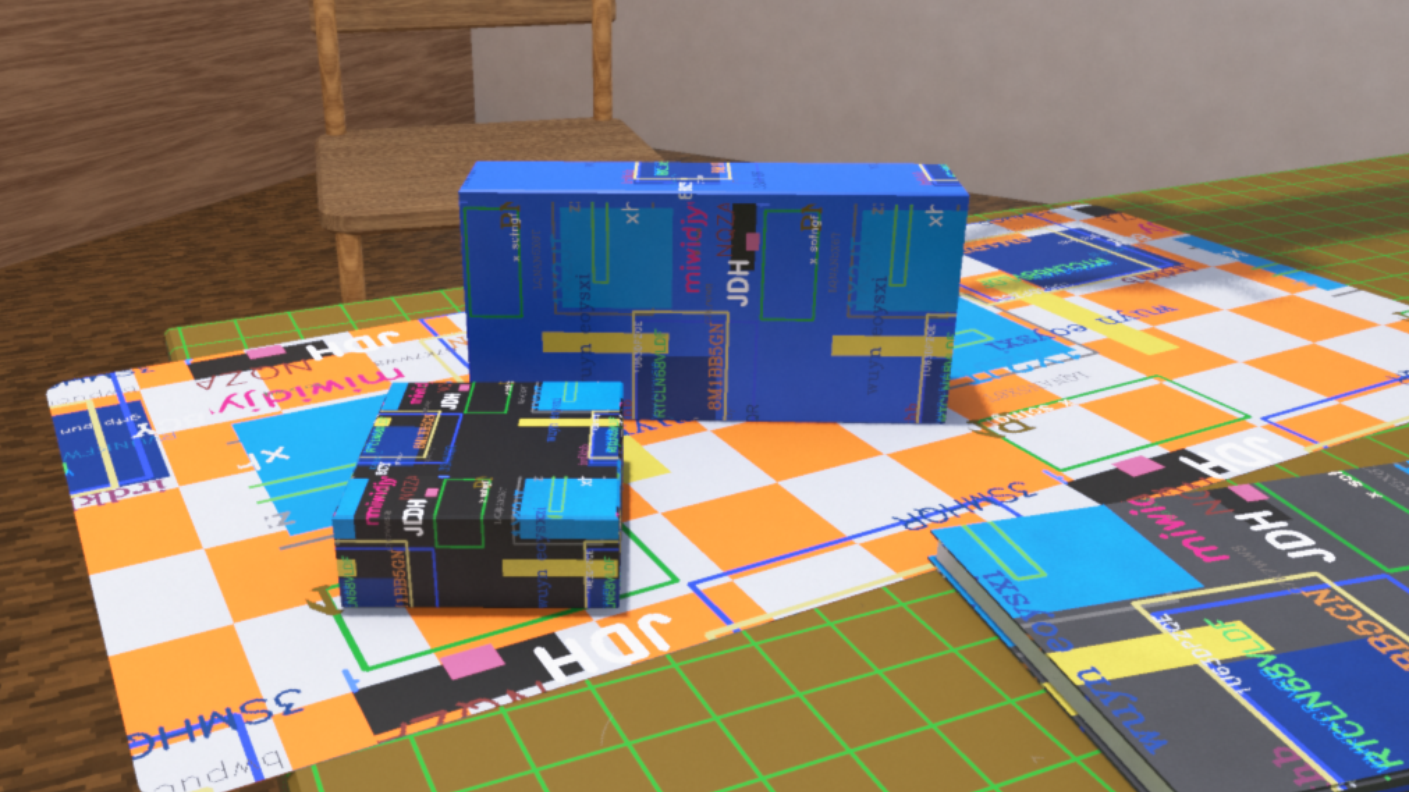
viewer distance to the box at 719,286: 0.439 m
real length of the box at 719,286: 0.169 m
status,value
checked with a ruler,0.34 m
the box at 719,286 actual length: 0.34 m
